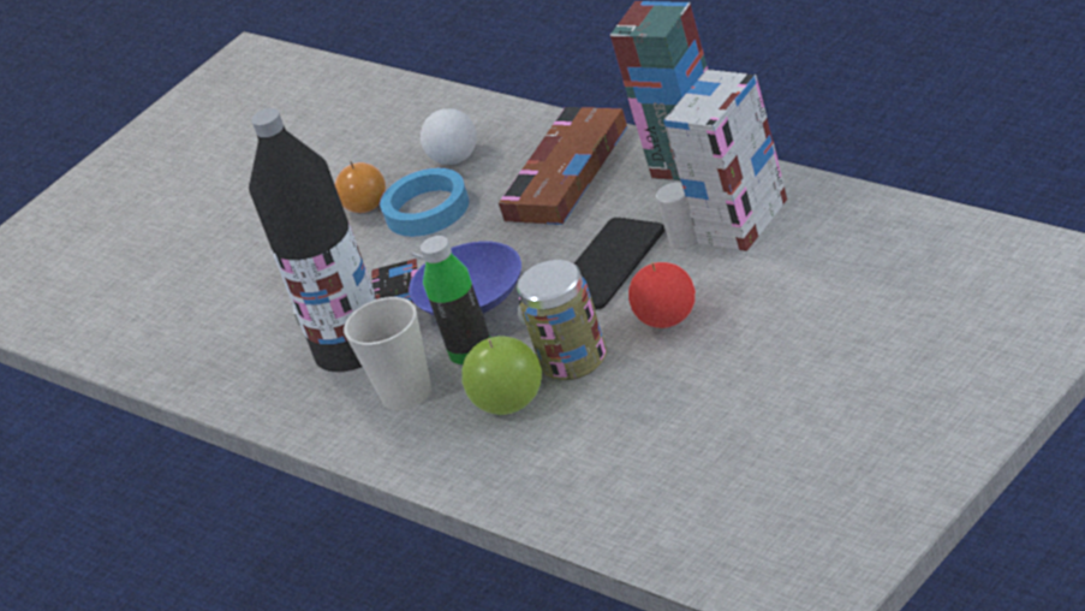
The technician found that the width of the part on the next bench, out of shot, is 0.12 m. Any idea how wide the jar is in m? 0.07
